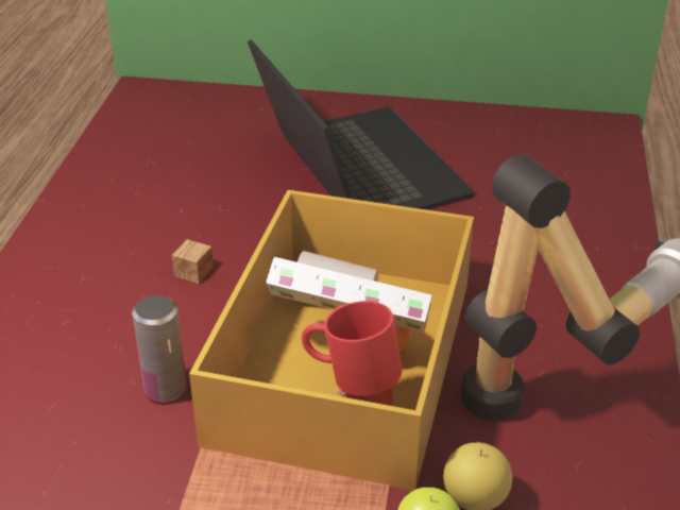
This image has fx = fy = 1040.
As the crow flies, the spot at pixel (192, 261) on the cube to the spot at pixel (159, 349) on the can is 0.25 m.
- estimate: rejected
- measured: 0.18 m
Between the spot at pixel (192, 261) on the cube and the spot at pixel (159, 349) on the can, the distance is 0.18 m.
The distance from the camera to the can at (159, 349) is 0.9 m.
